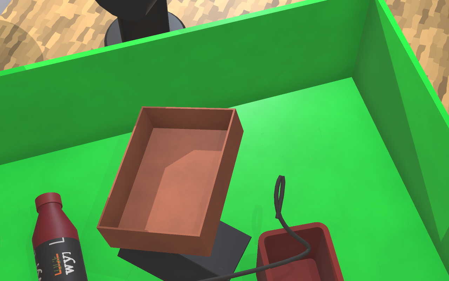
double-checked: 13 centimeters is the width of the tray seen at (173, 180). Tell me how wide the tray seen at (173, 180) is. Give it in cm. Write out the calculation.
Physical span ~ 13.0 cm (as stated)
No estimate is needed, so the answer is 13.0 cm.
